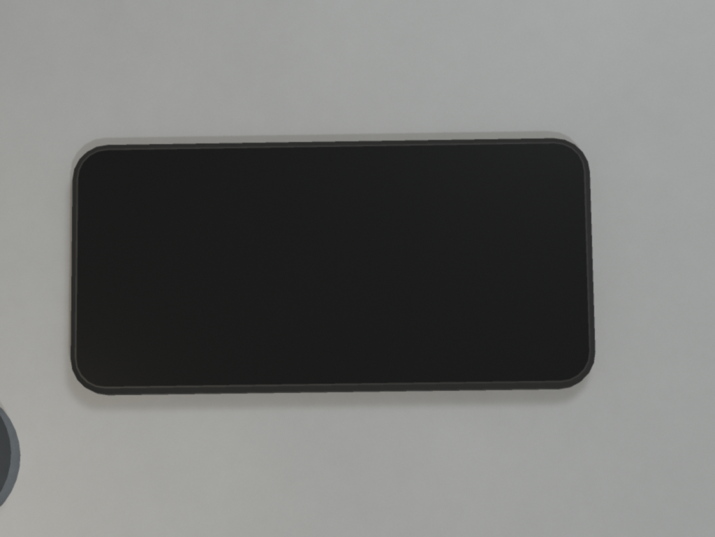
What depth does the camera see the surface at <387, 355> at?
Roughly 57.2 cm

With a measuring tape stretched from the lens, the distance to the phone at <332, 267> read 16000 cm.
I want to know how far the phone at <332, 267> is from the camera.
I think there's been a mix-up: it looks like 57.6 cm, not 16000 cm.

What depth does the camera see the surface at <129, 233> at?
Roughly 57.9 cm

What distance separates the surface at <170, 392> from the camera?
Roughly 57.3 cm

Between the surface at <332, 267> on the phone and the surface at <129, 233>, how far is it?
Roughly 6.2 cm

